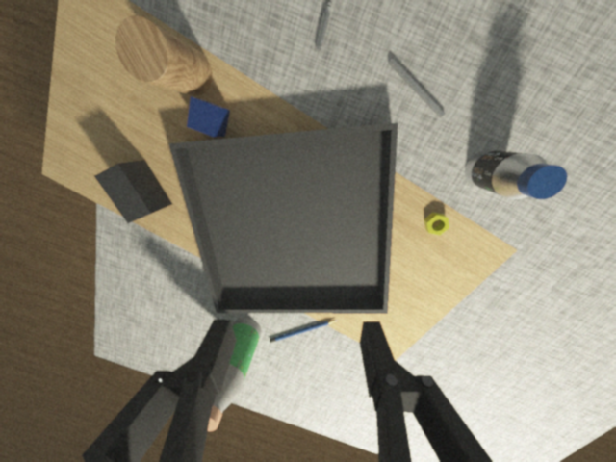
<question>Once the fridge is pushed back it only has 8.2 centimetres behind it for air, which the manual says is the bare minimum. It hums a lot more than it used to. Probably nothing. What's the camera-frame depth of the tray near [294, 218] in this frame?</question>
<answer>33.5 centimetres.</answer>
